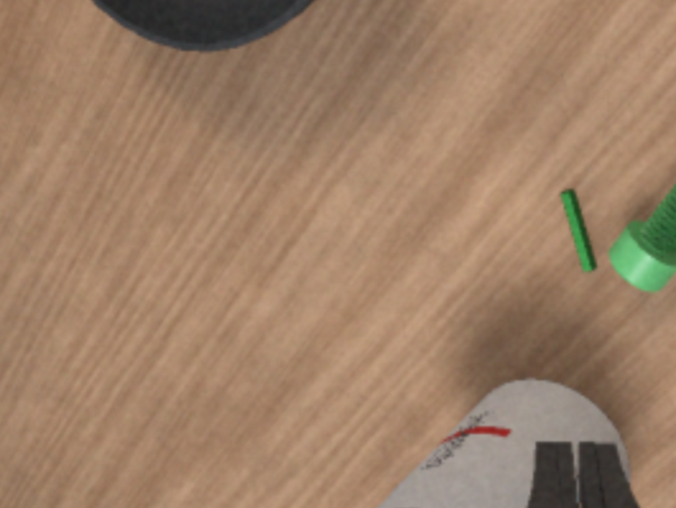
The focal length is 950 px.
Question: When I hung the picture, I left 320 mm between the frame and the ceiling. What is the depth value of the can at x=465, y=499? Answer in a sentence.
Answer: The can at x=465, y=499 sits about 313 mm away.

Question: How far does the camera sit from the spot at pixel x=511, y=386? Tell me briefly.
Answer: 388 mm or so.

